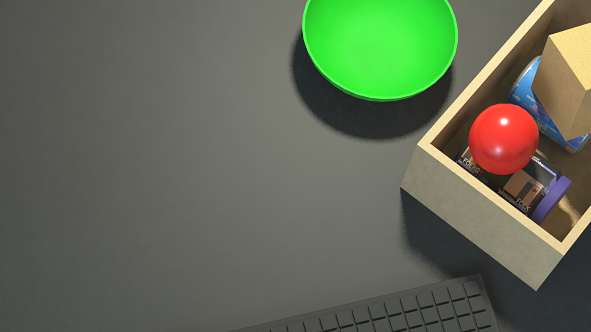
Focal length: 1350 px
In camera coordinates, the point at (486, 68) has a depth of 1.54 meters.
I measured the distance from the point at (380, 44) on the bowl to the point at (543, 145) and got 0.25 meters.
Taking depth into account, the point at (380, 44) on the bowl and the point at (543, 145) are 0.25 meters apart.
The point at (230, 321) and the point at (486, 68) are 0.44 meters apart.
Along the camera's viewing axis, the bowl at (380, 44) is 1.79 meters out.
